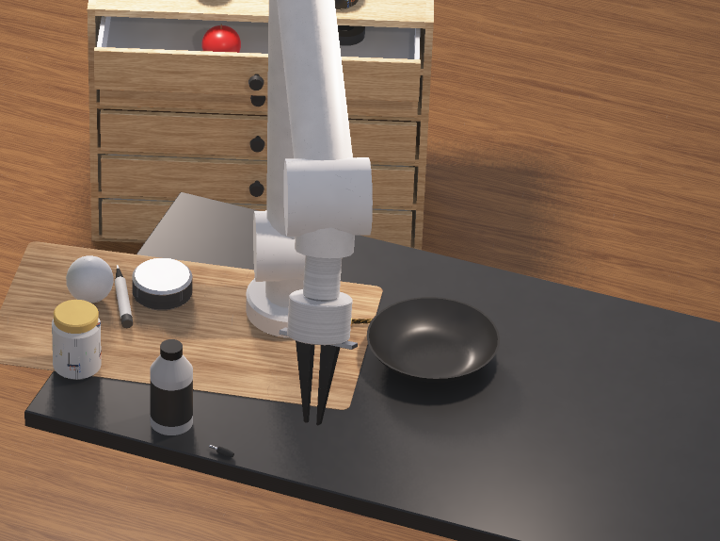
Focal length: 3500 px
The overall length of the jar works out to 0.11 m.
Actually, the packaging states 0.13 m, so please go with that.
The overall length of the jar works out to 0.13 m.
